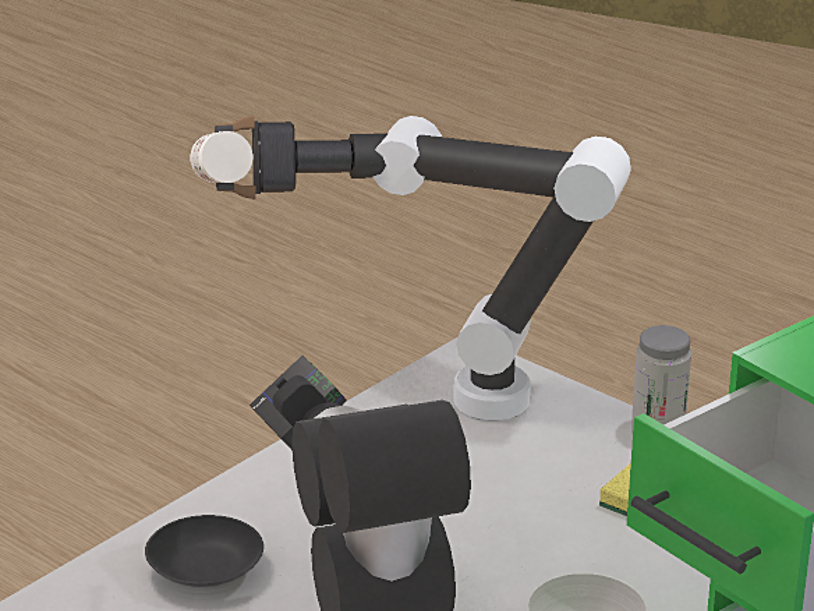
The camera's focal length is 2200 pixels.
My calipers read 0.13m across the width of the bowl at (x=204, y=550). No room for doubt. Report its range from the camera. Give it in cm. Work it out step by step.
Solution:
Physical size ~ 13.0 cm (given)
Opposite edges: (145, 551), (262, 551)
Size in the image = 262 - 145 = 117 px
Distance from the camera = focal length * physical size / size in the image = 2200 * 13.0 / 117 = 244.4 cm
